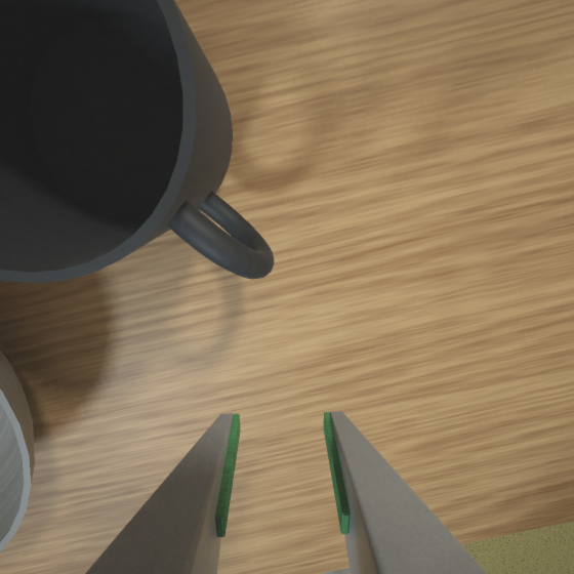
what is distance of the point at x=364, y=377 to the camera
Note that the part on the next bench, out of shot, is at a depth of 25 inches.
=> 8.3 inches
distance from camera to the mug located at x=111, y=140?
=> 6.3 inches
